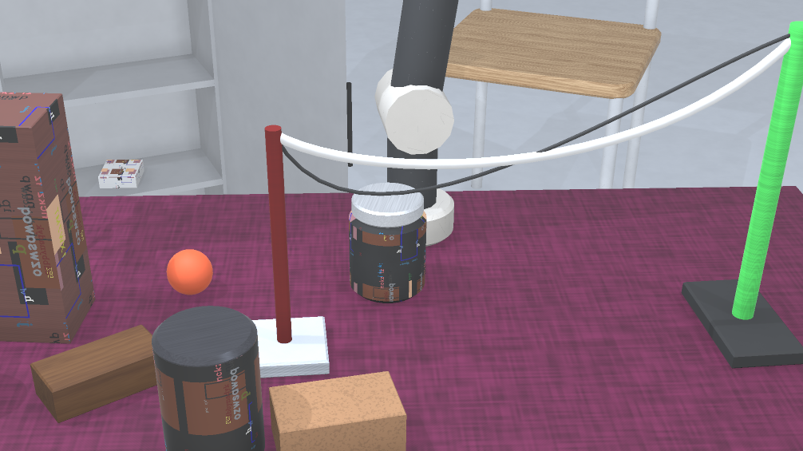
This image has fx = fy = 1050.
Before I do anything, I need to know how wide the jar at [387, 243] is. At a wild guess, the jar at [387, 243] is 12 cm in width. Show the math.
Distance ≈ 95.6 cm
Endpoints: (349, 247), (425, 247)
Size in pixels = 425 - 349 = 76 px
Physical size = distance · size in pixels / focal length = 95.6 · 76 / 1050 = 6.9 cm
